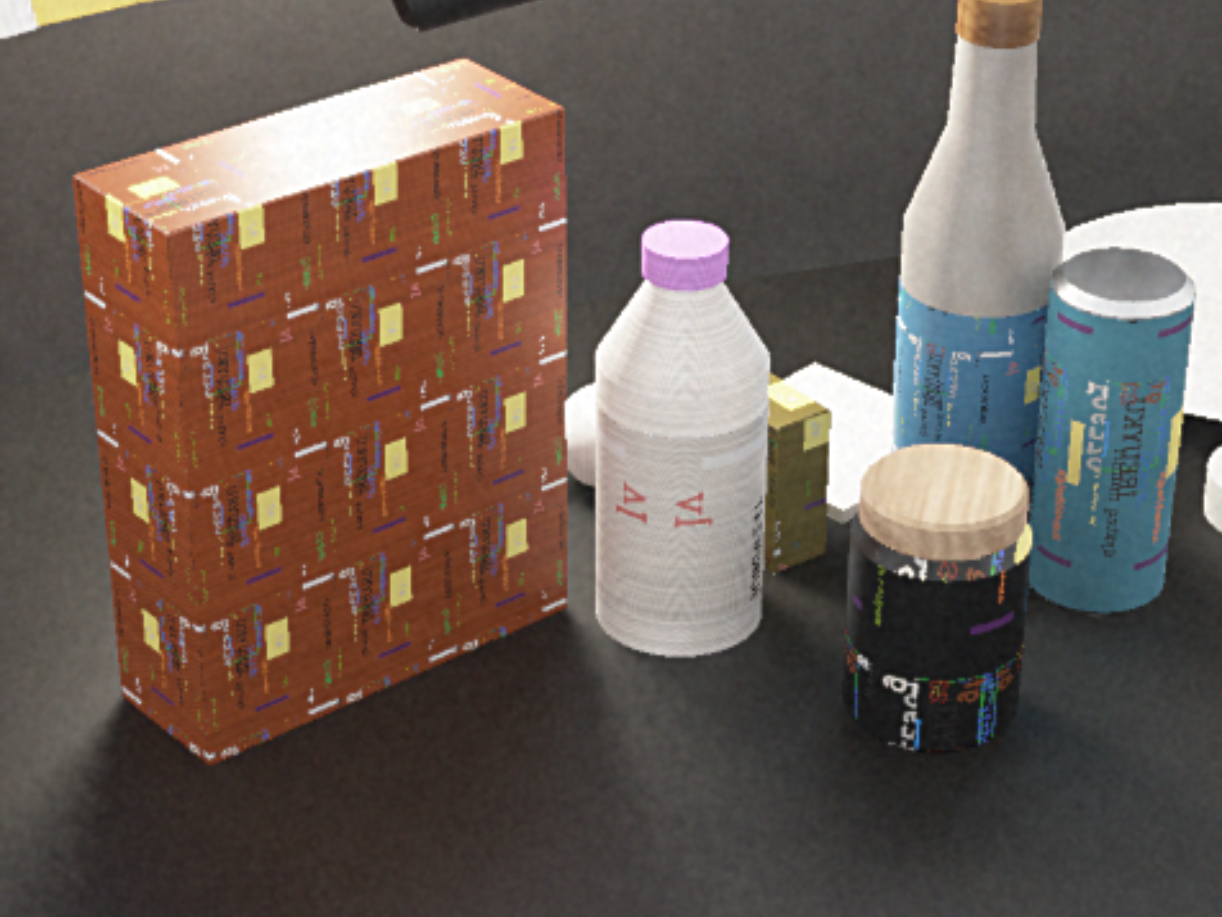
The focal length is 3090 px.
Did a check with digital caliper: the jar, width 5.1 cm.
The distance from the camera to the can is 93.9 cm.
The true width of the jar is 5.1 cm.
